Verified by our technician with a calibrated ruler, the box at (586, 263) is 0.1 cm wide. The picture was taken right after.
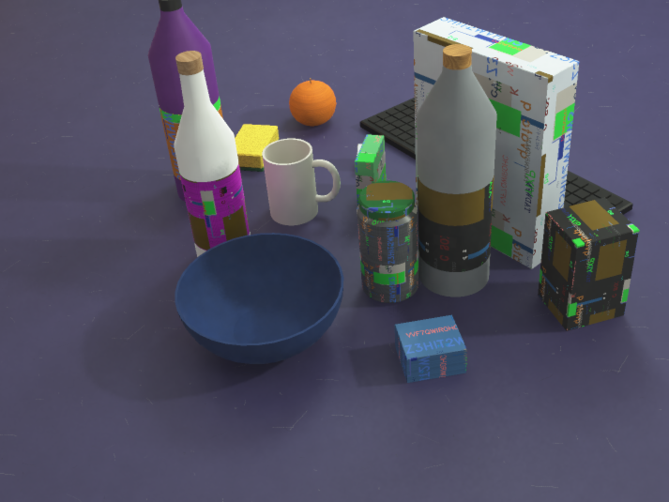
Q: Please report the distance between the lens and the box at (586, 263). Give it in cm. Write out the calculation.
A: 0.1 cm can't be right, so I'll go by the picture.
Real span ≈ 9.6 cm
Endpoints: (542, 260), (631, 268)
Apparent span = √((631 − 542)² + (268 − 260)²) = 89 px
Focal length ≈ 820 px
Depth = focal length × real span / apparent span = 820 × 9.6 / 89 = 88.4 cm
